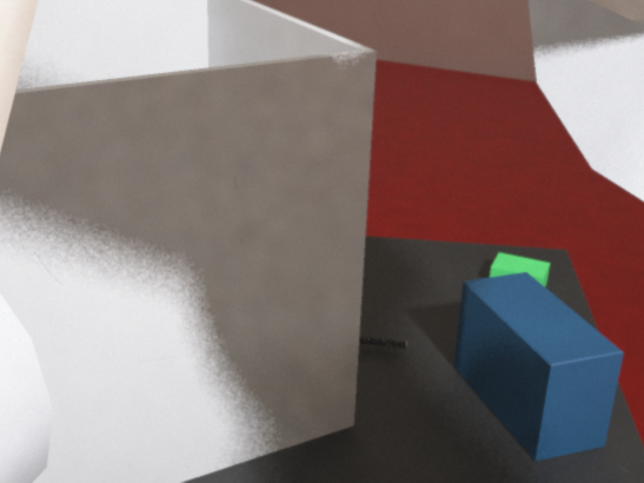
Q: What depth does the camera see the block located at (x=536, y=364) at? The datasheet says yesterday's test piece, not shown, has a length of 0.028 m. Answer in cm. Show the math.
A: Physical size ≈ 10.7 cm
Edges: (460, 307), (607, 429)
Apparent size = sqrt((607 - 460)^2 + (429 - 307)^2) = 191 px
Focal length ≈ 870 px
Distance from the camera = focal length * physical size / apparent size = 870 * 10.7 / 191 = 48.7 cm
